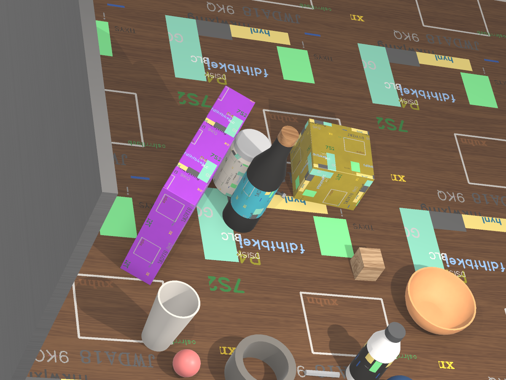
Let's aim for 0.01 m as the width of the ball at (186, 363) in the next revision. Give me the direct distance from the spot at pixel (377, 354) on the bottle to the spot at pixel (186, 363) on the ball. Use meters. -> 0.3 m
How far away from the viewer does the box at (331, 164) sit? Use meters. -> 2.76 m
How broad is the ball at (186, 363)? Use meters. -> 0.04 m
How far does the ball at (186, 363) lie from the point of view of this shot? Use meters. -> 2.47 m
